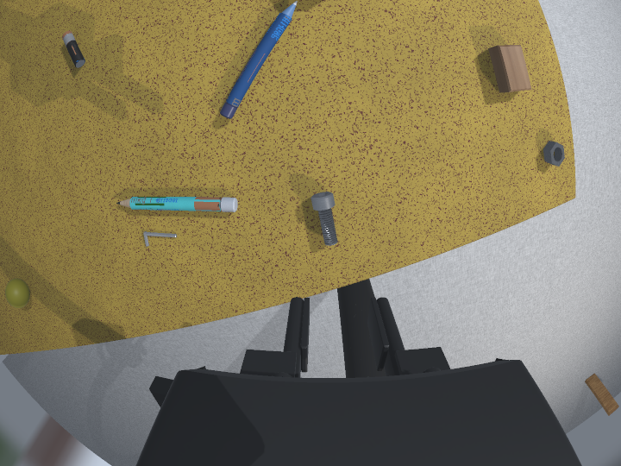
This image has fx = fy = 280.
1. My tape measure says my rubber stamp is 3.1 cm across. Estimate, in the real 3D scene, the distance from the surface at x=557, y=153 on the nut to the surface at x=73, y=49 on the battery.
43.2 cm
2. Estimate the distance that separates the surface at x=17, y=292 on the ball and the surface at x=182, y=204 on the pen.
32.1 cm
